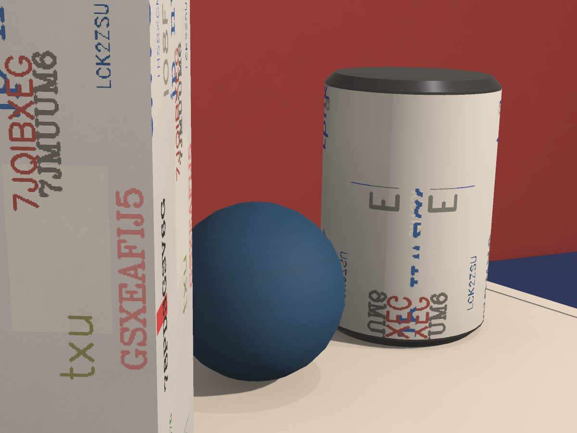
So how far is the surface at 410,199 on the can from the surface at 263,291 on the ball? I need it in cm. around 8.2 centimeters
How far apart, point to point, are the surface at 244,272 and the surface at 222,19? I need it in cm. around 257 centimeters
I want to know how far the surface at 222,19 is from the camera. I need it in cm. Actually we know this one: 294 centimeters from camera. 294 centimeters
